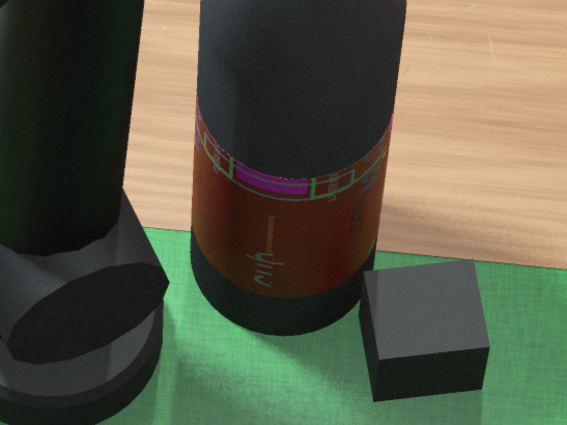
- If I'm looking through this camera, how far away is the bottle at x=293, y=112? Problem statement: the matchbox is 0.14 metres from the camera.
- 1.75 metres
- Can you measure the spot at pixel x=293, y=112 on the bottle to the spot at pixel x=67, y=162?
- 0.1 metres
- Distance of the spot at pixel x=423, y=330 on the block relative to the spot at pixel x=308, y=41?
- 0.22 metres
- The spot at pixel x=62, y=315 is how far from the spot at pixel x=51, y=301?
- 0.02 metres
